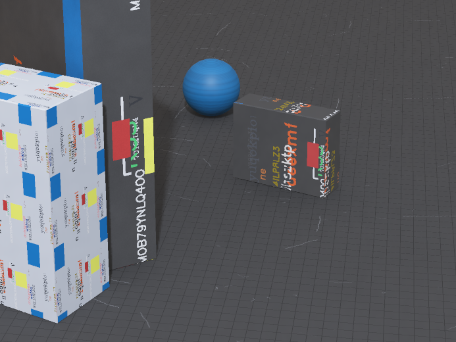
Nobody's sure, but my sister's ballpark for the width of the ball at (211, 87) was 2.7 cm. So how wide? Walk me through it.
Depth ≈ 120.0 cm
Opposite edges: (183, 87), (239, 87)
Apparent span = 239 - 183 = 56 px
Focal length ≈ 1230 px
Actual span = depth * apparent span / focal length = 120.0 * 56 / 1230 = 5.5 cm
